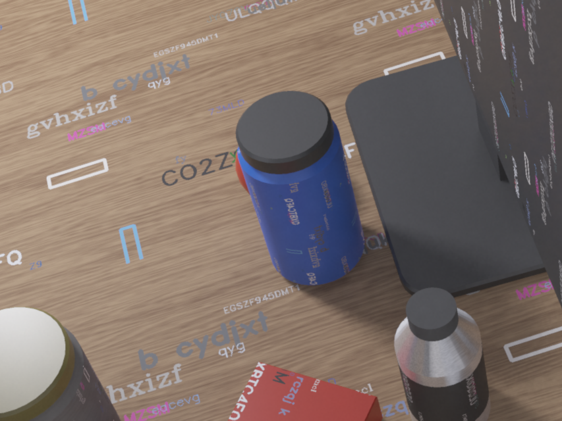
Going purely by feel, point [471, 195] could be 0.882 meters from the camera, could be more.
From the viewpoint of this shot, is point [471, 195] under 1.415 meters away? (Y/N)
Y
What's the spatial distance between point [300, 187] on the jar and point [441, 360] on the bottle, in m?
0.153
